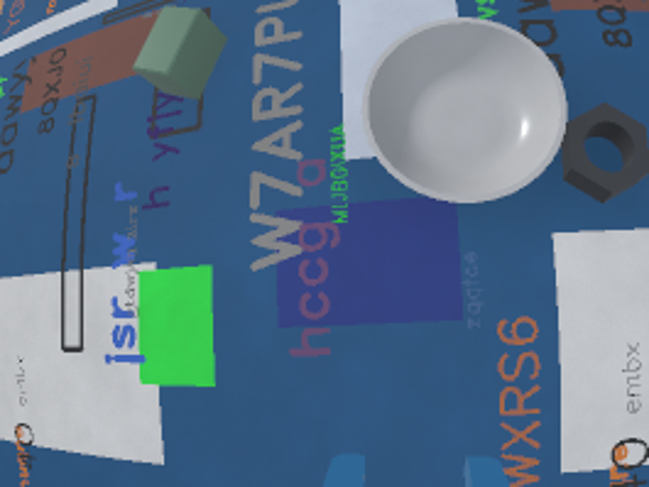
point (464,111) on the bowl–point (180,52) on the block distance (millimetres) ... 151
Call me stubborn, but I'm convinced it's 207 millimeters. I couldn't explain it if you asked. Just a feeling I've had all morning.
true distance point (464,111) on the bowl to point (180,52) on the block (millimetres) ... 151
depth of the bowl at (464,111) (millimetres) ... 243
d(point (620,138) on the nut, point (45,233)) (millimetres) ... 342
